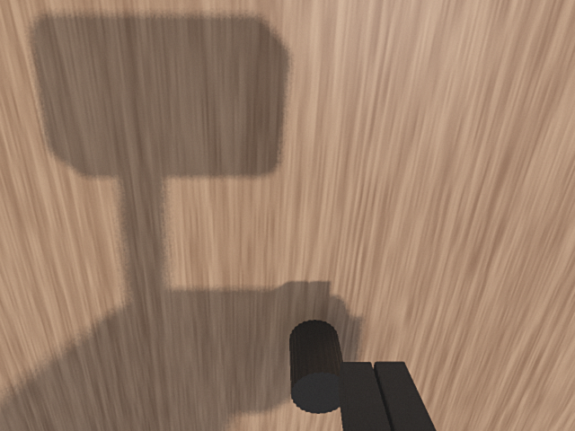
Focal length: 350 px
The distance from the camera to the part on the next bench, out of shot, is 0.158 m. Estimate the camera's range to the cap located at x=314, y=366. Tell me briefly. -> Approximately 0.116 m.
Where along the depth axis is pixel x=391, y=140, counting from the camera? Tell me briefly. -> About 0.11 m.
